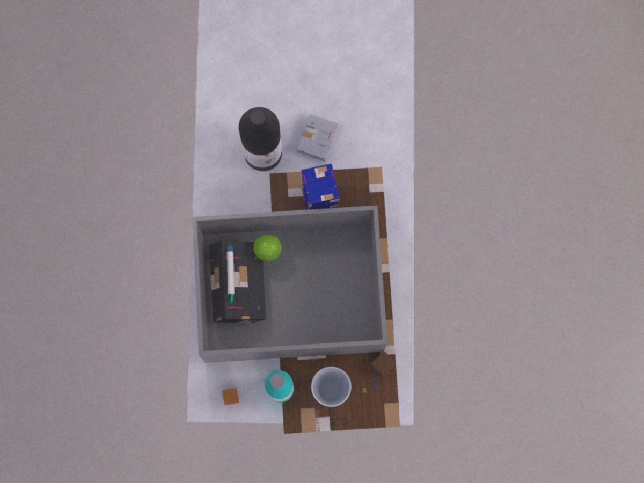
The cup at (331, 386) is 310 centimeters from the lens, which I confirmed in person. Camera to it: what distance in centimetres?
310
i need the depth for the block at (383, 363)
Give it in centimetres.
307
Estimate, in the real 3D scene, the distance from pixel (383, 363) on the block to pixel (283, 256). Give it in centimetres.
33
